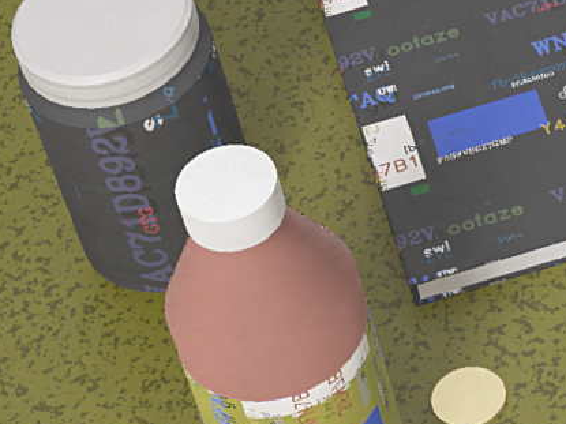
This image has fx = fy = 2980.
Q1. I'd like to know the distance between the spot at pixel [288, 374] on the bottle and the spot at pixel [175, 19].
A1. 15.7 cm.

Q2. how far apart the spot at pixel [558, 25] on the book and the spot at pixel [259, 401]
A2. 25.9 cm.

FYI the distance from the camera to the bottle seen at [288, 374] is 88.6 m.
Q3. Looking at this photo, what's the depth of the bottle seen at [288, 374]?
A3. That 88.6 m doesn't fit this picture. I'd estimate 88.6 cm.

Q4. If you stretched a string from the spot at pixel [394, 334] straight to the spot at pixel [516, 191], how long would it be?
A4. 6.8 cm.

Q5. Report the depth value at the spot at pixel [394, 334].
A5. 102.7 cm.

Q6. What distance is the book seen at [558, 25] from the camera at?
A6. 109.3 cm.

